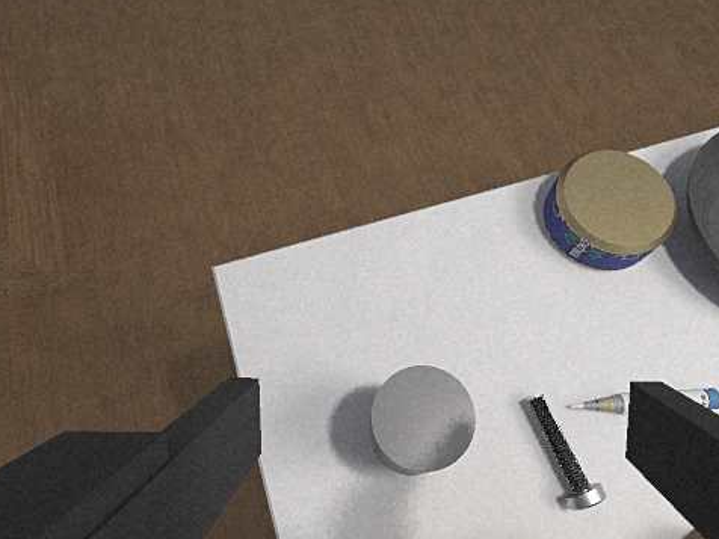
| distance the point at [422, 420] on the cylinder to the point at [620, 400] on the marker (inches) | 5.9 |
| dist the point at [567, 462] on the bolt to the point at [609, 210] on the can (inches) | 6.6 |
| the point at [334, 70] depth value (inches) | 60.7 |
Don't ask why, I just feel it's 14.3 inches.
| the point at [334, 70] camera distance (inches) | 60.7 |
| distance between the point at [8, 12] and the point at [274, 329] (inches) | 72.7 |
